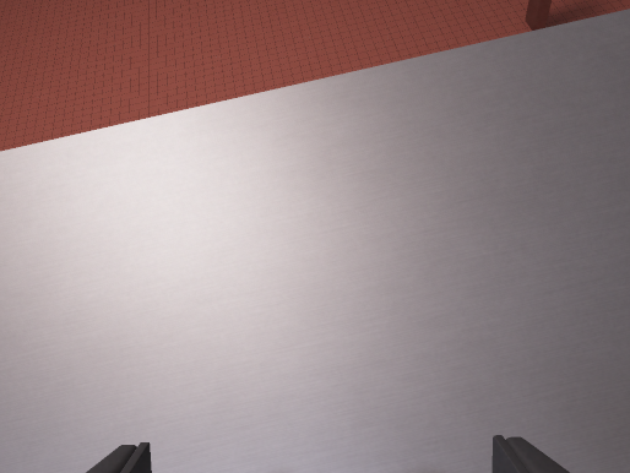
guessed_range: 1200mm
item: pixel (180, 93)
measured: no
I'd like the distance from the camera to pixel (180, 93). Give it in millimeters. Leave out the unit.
1638

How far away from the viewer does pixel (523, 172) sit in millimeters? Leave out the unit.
404

